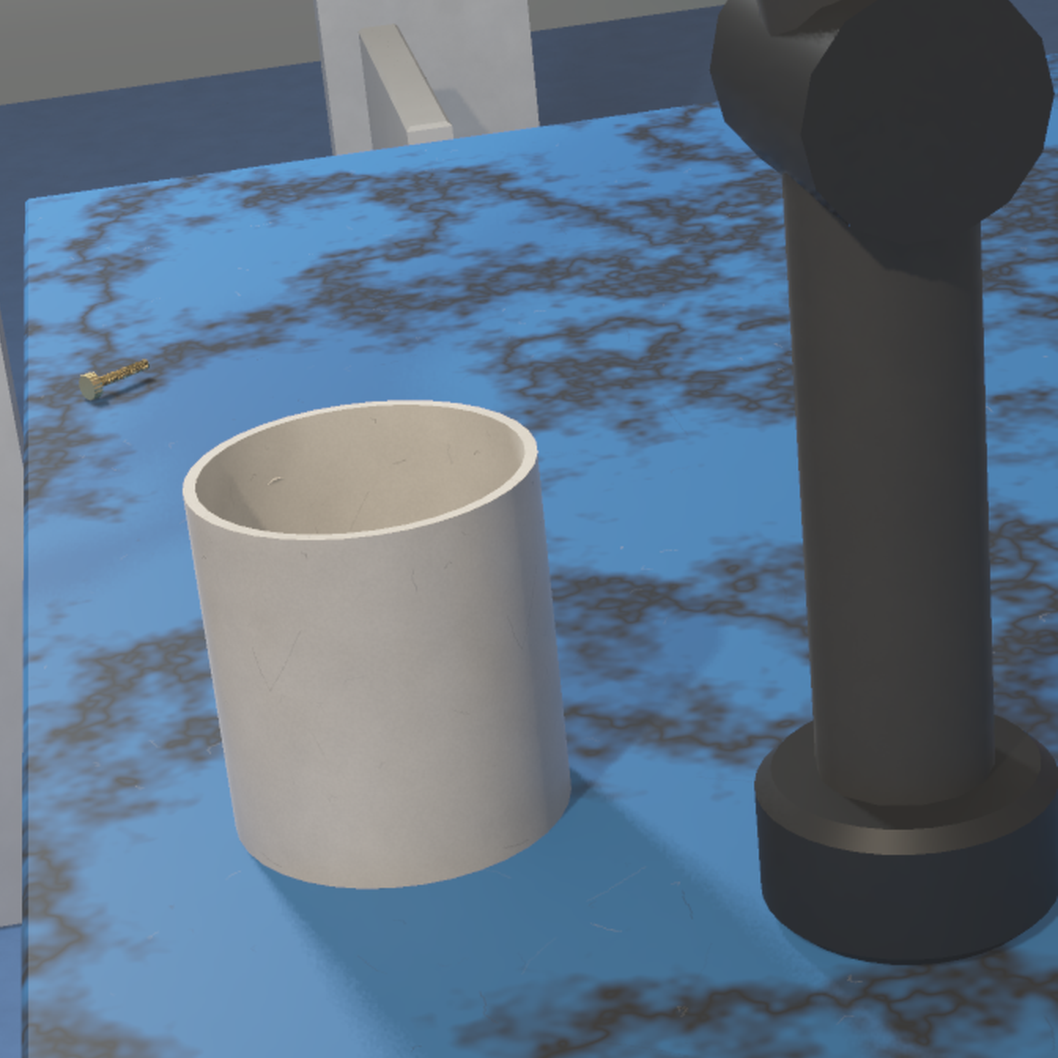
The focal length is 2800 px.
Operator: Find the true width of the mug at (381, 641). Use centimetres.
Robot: About 8.5 cm.
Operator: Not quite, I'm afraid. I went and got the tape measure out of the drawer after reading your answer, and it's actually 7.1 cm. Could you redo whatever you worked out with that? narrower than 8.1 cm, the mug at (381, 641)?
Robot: yep
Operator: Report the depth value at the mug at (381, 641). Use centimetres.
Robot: The camera is 54.4 cm from the mug at (381, 641).
